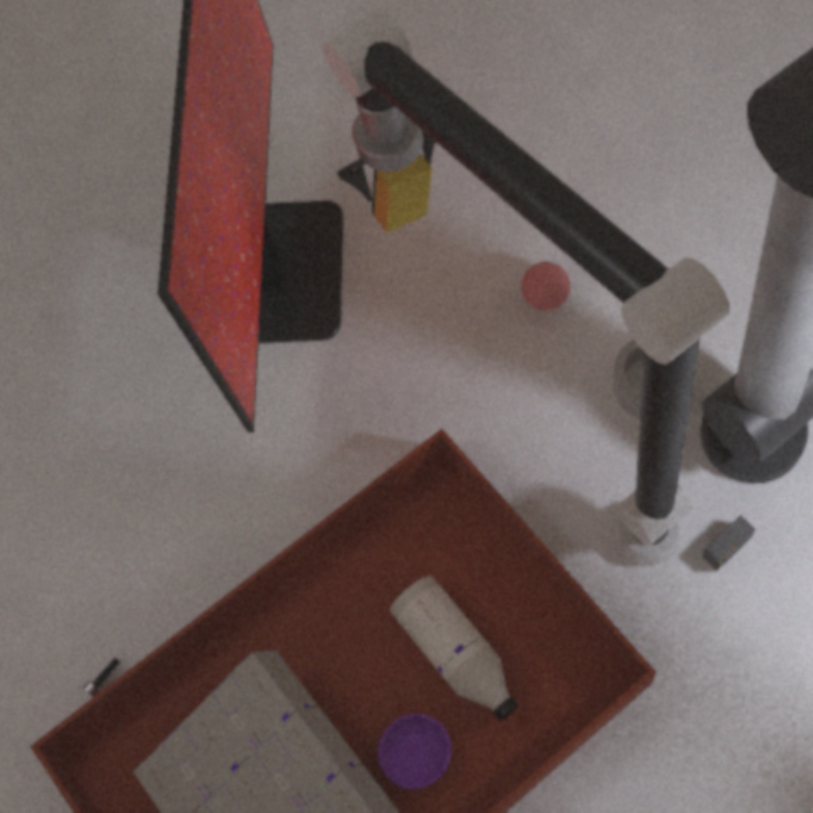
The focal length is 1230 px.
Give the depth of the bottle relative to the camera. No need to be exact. About 5 feet.
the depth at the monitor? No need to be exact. About 5 feet.
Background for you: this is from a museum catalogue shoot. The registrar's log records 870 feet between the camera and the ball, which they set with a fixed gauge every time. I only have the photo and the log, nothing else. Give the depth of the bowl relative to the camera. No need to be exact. About 5 feet.
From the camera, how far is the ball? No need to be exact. It looks closer to 5 feet, so I'd double-check that 870 feet.
